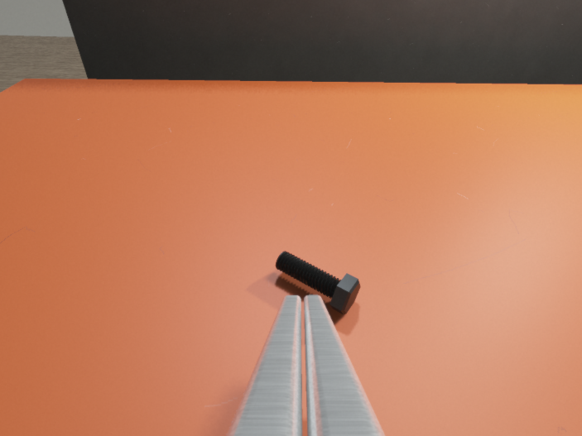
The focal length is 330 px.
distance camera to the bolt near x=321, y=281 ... 14.7 centimetres
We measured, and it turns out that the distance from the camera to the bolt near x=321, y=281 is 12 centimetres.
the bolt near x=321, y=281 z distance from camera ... 12 centimetres
